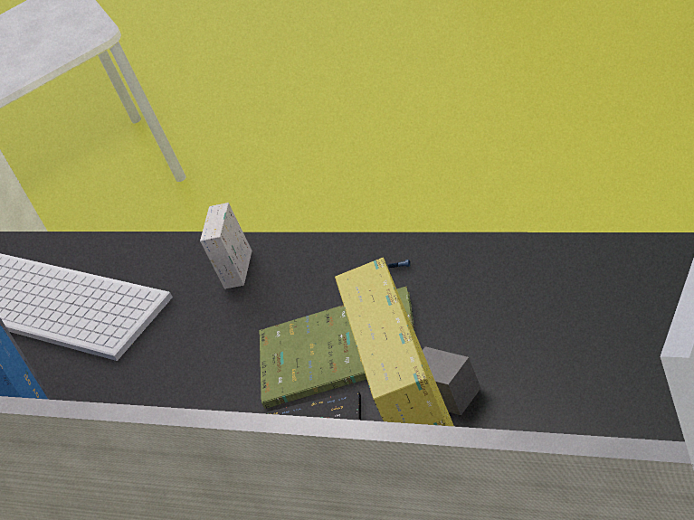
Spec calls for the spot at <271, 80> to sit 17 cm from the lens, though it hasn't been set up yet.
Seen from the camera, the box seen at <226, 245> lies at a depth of 224 cm.
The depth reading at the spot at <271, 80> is 447 cm.
